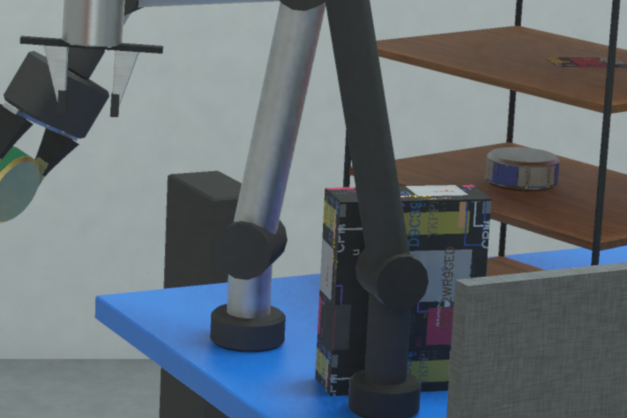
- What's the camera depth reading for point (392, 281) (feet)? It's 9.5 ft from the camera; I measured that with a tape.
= 9.5
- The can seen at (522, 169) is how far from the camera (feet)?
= 10.9
